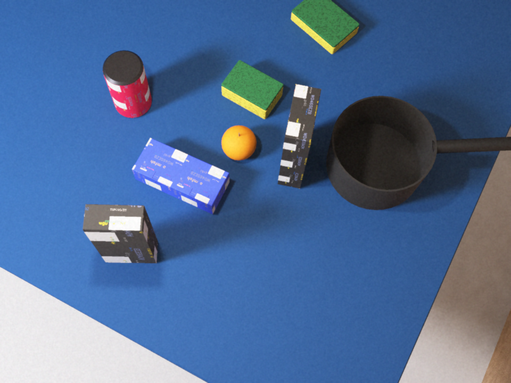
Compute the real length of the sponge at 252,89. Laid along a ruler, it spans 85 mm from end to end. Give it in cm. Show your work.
True span ≈ 8.5 cm (given)
No estimate is needed, so the answer is 8.5 cm.
